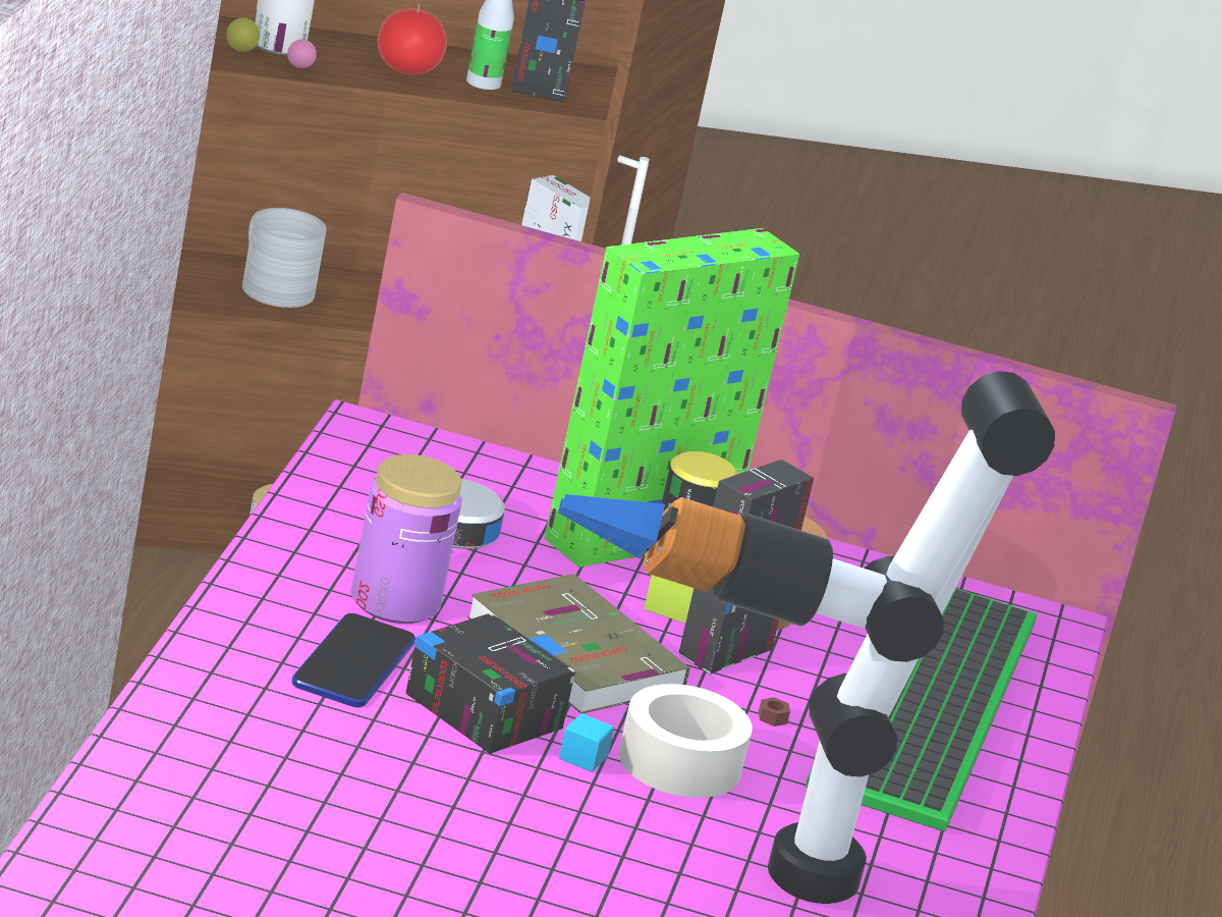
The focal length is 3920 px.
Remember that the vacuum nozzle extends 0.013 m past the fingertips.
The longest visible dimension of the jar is 0.15 m.
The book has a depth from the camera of 3.57 m.
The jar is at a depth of 3.54 m.
